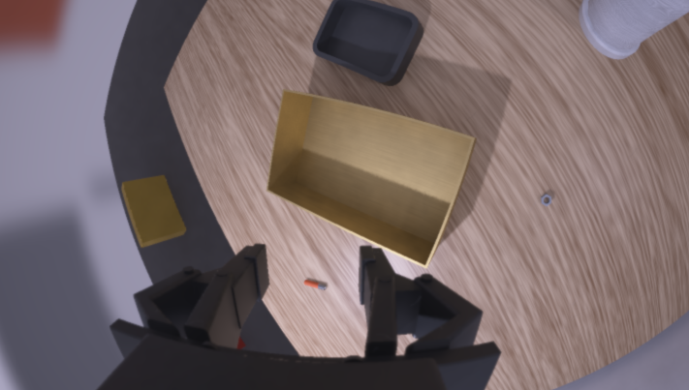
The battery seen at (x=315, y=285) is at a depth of 463 mm.
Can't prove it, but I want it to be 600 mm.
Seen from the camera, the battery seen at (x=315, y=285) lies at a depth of 463 mm.
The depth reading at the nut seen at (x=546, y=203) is 261 mm.
